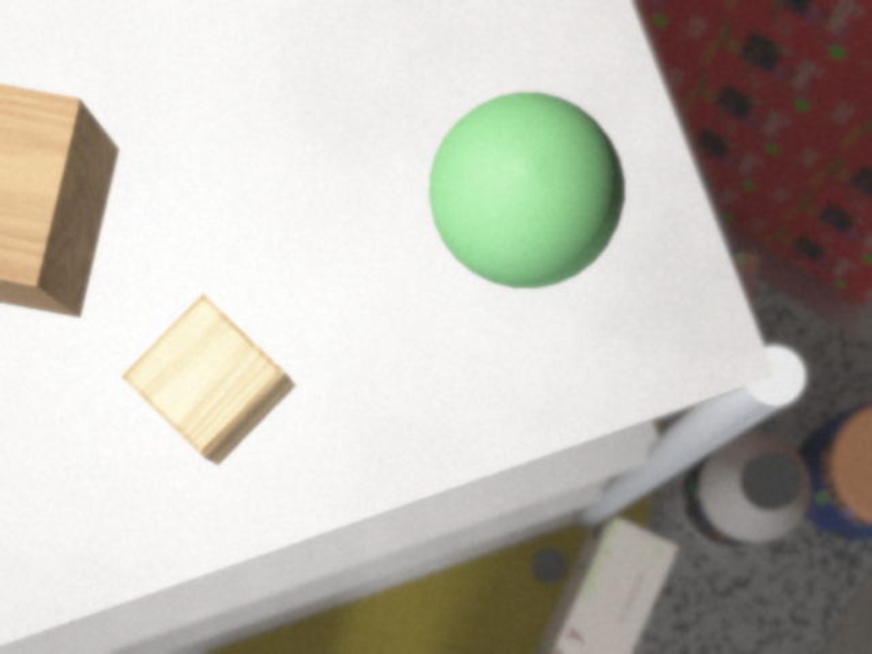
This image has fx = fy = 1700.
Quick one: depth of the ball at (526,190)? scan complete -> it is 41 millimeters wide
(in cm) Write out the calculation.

Physical size = 4.1 cm (as stated)
Edge pixels: (429, 190), (624, 190)
Size in pixels = 624 − 429 = 195 px
Distance from the camera = focal length × physical size / size in pixels = 1700 × 4.1 / 195 = 35.7 cm
